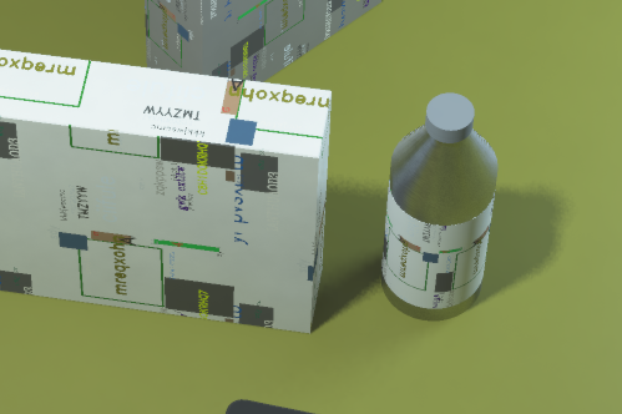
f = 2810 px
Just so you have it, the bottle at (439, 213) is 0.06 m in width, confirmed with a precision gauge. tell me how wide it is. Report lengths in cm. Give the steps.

True size = 6.0 cm (from the question)
No estimate is needed, so the answer is 6.0 cm.
